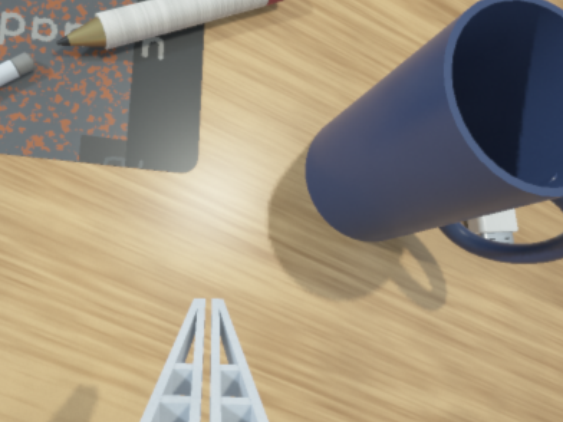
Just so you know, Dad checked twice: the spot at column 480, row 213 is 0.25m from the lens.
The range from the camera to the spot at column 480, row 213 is 0.25m.
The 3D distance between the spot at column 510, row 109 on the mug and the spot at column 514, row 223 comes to 0.11m.
